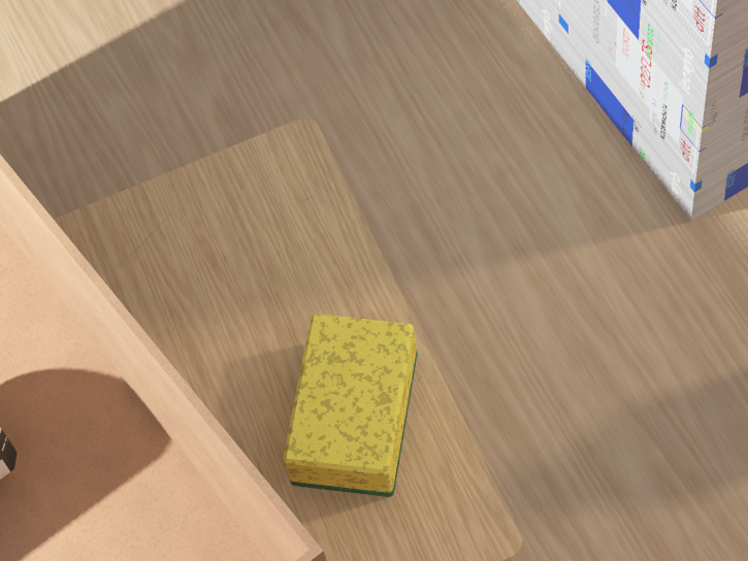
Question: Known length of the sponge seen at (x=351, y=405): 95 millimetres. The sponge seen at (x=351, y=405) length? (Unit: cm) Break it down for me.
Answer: Real size ≈ 9.5 cm (given)
There's nothing to calculate: the length is 9.5 cm.
